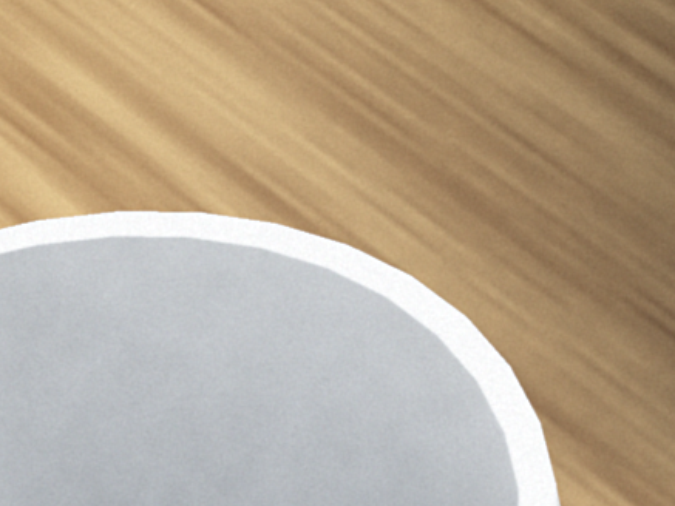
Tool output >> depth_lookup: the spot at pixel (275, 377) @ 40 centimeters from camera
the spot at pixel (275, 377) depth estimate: 40 centimeters
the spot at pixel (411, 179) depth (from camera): 52 centimeters
